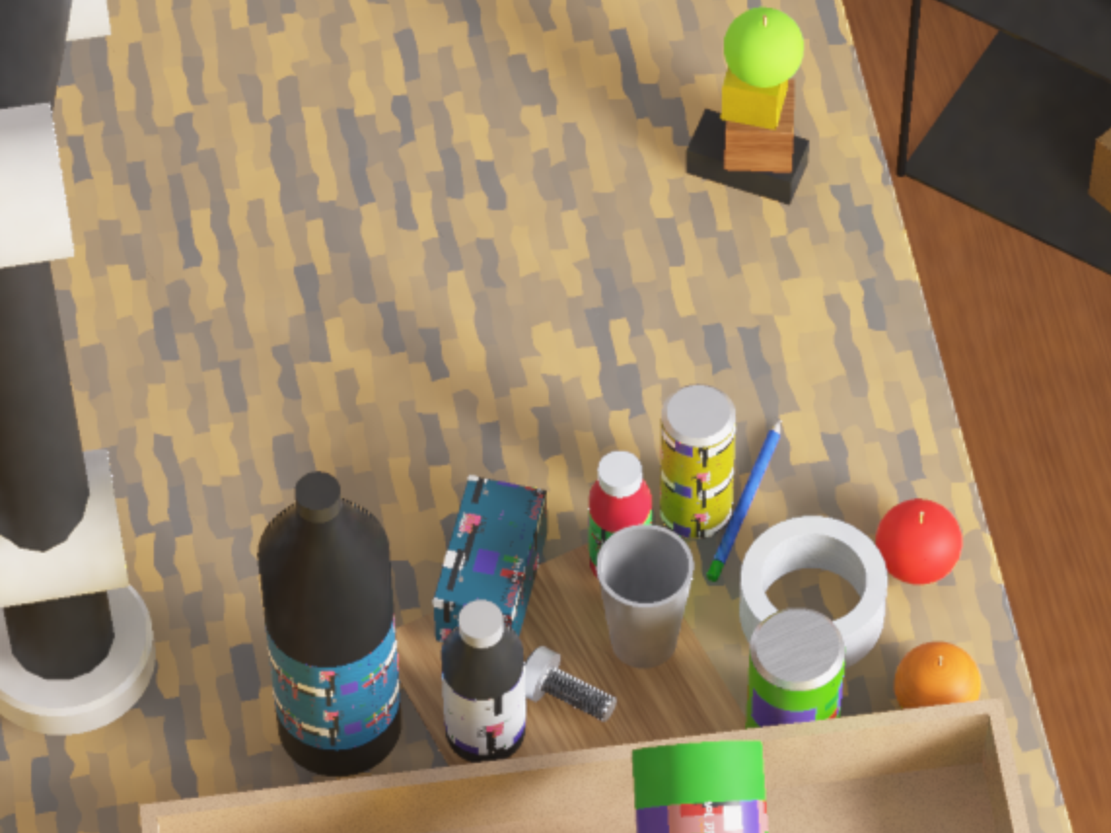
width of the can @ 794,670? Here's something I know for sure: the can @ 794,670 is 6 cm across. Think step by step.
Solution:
Physical size = 6.0 cm (as stated)
So the width is 6.0 cm.
